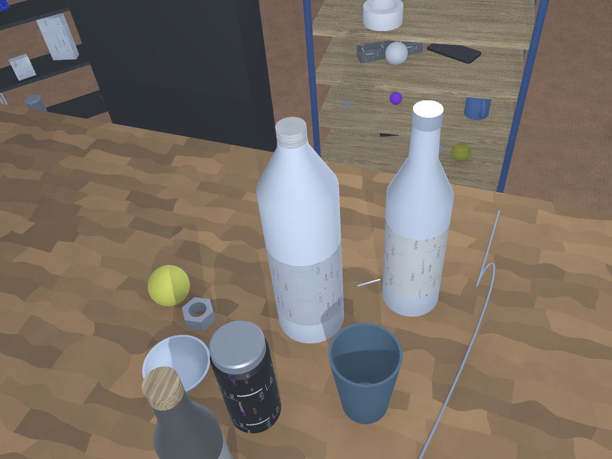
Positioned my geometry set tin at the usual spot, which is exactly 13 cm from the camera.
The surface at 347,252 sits 84.7 cm from the camera.
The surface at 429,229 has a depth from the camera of 64.1 cm.
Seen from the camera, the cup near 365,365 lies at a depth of 67.3 cm.
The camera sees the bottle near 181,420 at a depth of 47.7 cm.
